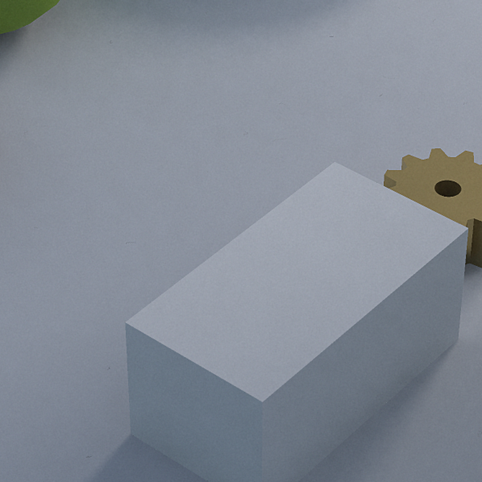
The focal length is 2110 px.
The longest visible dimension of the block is 0.104m.
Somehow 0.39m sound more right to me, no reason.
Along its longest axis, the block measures 0.104m.
